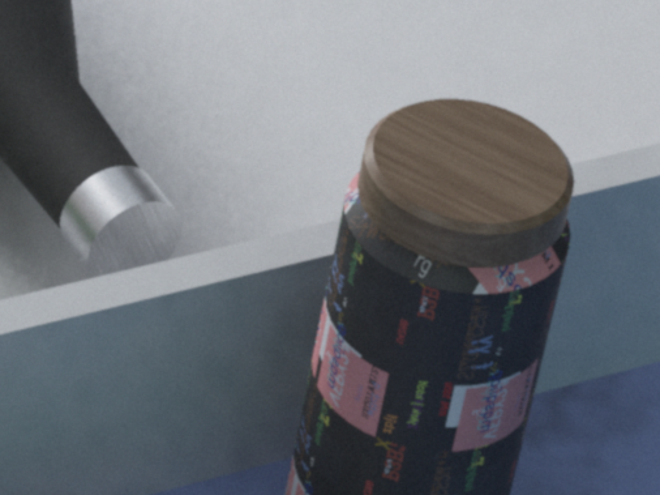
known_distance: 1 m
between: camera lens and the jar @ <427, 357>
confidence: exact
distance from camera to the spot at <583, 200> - 1.08 m.
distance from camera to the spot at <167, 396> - 1.05 m.
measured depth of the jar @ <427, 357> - 1 m.
